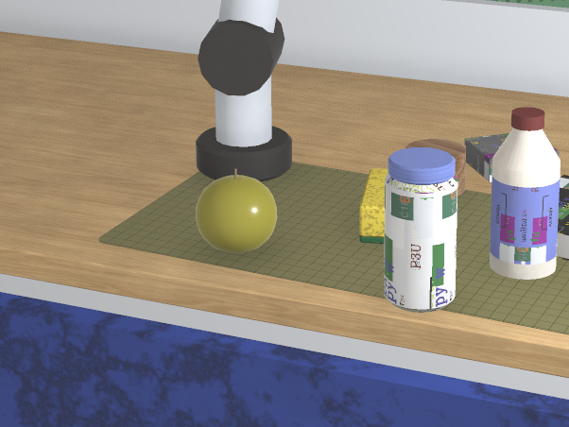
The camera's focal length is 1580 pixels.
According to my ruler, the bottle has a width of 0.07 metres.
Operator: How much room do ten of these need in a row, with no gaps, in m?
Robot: 0.7 metres.
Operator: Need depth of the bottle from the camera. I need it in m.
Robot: 1.65 metres.
